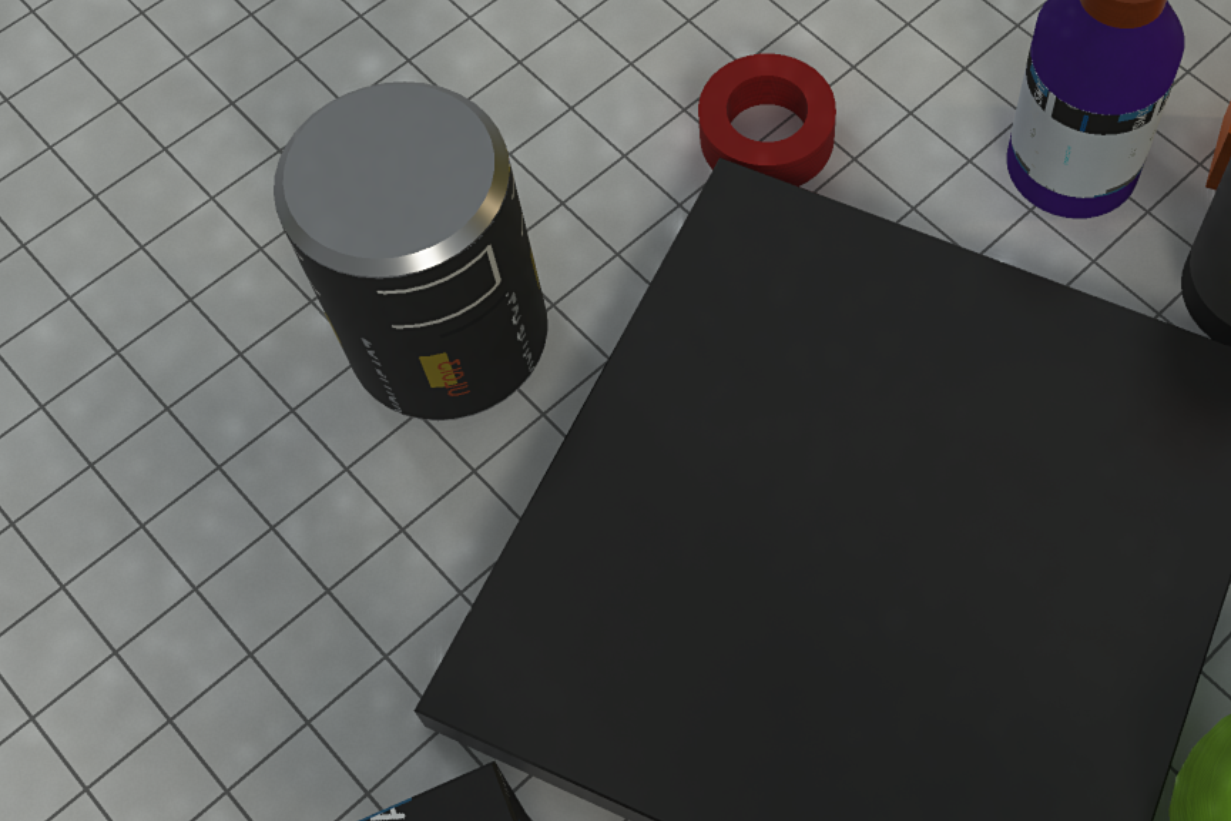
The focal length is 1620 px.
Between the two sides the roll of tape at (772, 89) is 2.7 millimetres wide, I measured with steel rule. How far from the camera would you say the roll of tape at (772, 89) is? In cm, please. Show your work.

2.7 millimetres can't be right, so I'll go by the picture.
True size ≈ 5.4 cm
Opposite edges: (700, 102), (834, 129)
Apparent size = sqrt((834 - 700)^2 + (129 - 102)^2) = 137 px
Distance = focal length * true size / apparent size = 1620 * 5.4 / 137 = 63.9 cm
